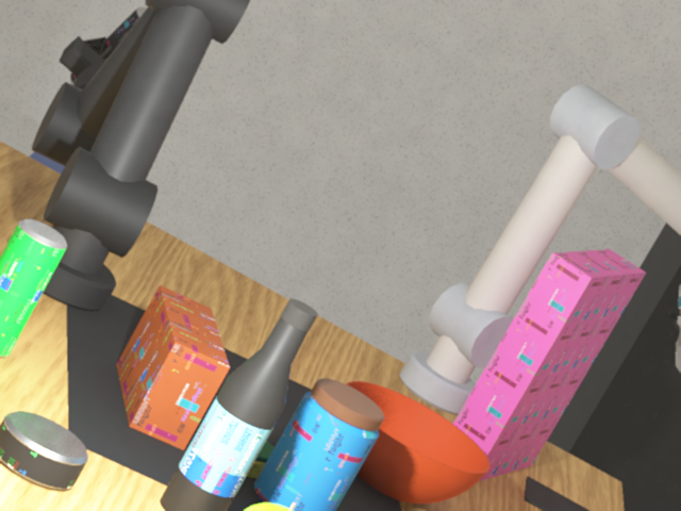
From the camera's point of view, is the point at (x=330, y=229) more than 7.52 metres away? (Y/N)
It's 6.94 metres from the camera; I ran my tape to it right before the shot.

N

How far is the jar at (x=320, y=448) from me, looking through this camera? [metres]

Along the camera's viewing axis, the jar at (x=320, y=448) is 2.9 metres out.

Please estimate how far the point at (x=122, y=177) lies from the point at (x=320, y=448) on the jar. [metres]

A string stretched from the point at (x=320, y=448) on the jar to the point at (x=122, y=177) would measure 0.51 metres.

